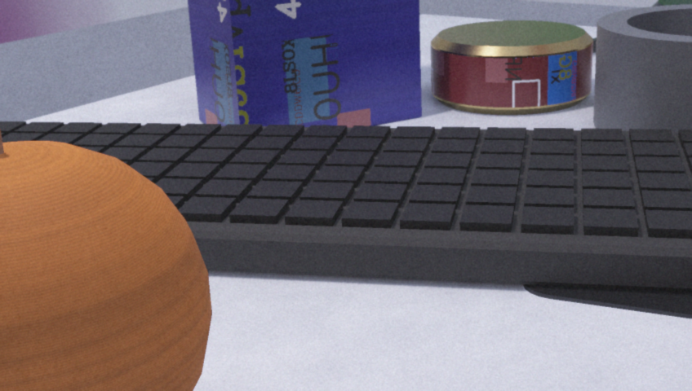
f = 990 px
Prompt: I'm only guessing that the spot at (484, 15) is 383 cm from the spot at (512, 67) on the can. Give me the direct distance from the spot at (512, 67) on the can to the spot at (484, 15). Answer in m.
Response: 4.708

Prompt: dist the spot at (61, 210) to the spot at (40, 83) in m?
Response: 4.004

